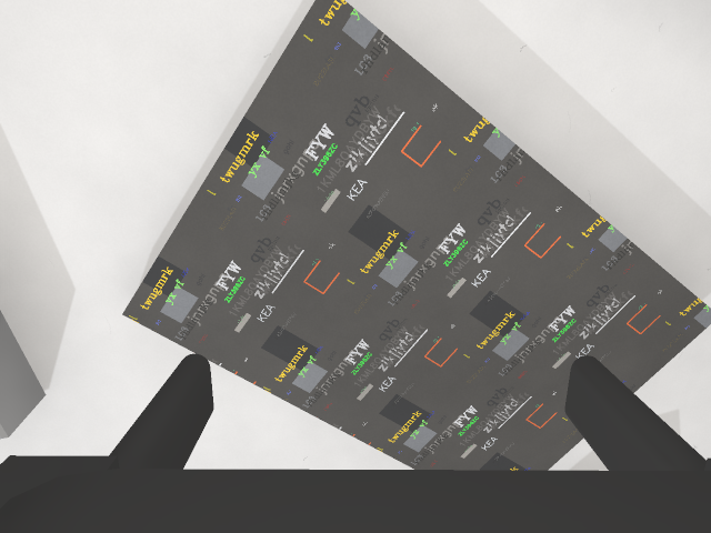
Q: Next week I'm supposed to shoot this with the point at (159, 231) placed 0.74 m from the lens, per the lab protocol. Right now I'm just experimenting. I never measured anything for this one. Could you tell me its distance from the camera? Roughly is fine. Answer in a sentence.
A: The camera is 0.2 m from the point at (159, 231).
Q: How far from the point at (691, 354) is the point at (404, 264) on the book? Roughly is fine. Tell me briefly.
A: Around 0.17 m, point to point.
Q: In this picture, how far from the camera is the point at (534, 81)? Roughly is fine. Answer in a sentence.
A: The point at (534, 81) sits about 0.18 m away.
